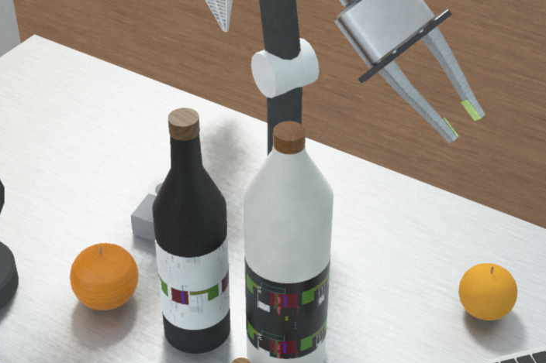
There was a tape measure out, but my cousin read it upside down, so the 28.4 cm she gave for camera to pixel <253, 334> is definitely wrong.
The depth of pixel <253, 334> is 109.2 cm.
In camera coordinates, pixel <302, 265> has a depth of 100.2 cm.
